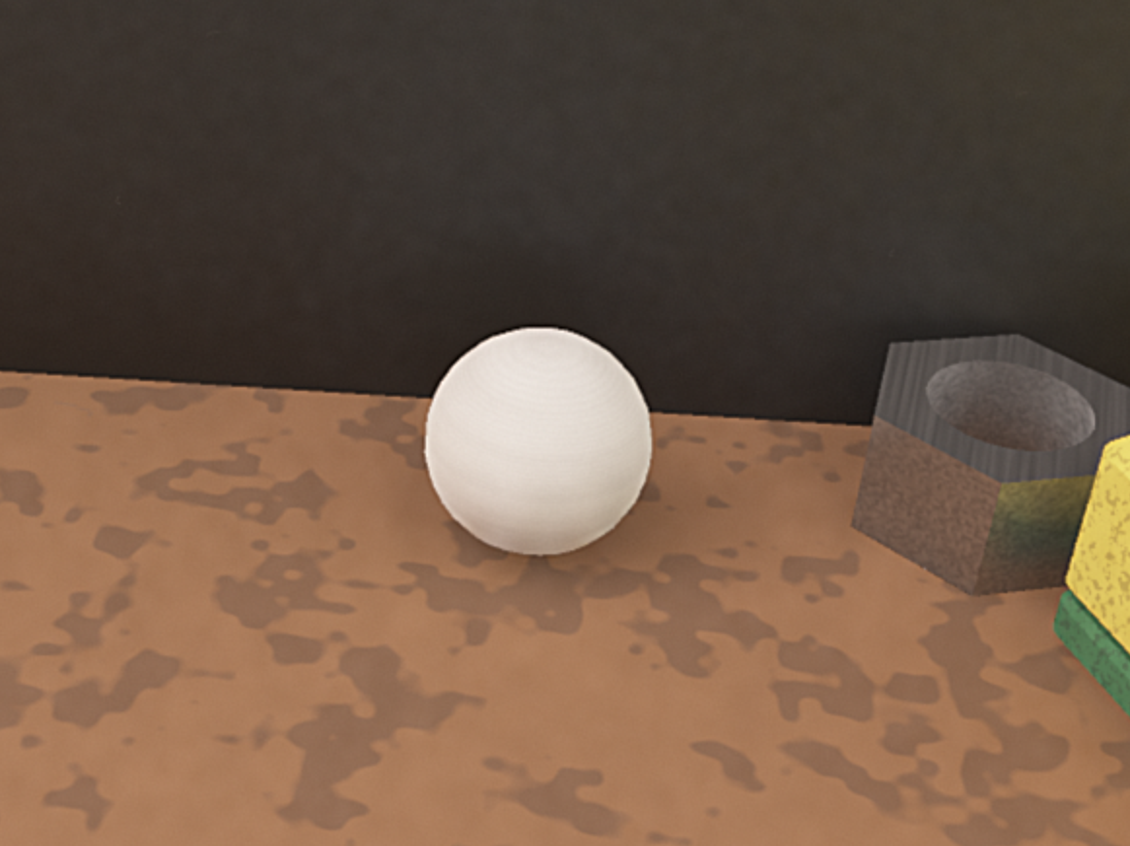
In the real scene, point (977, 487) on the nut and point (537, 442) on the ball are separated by 2.1 in, point to point.
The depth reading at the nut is 9.4 in.
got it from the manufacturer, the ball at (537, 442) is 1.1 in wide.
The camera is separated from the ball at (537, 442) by 9.7 in.
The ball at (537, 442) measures 1.1 in across.
